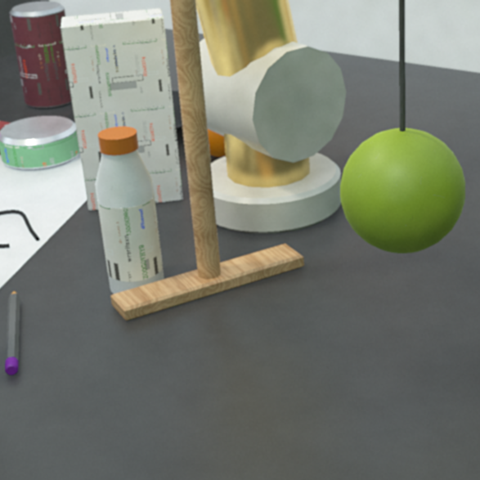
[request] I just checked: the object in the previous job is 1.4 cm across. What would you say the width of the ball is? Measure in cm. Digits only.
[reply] 6.4
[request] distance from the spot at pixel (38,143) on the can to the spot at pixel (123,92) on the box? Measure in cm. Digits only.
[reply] 17.5
